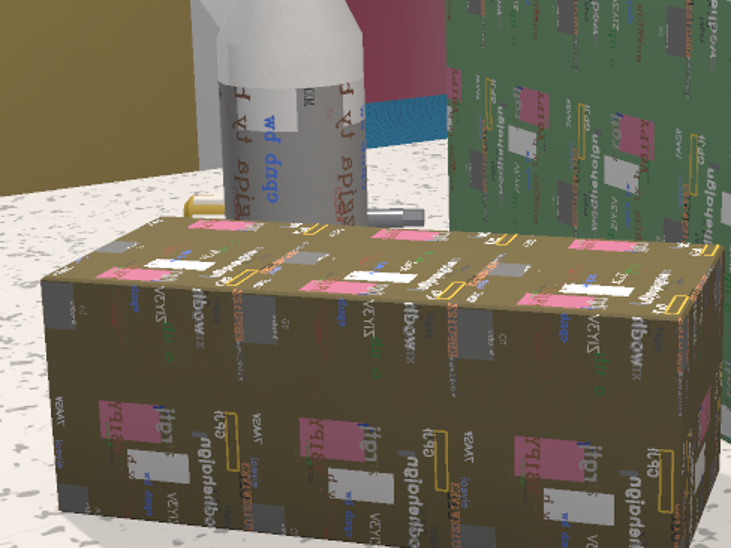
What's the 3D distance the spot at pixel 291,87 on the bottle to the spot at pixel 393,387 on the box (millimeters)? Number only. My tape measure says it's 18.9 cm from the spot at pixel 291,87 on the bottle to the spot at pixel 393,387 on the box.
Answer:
189
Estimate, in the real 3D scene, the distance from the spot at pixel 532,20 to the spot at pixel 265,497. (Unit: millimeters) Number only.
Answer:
198
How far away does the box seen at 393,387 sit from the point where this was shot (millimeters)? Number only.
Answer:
417
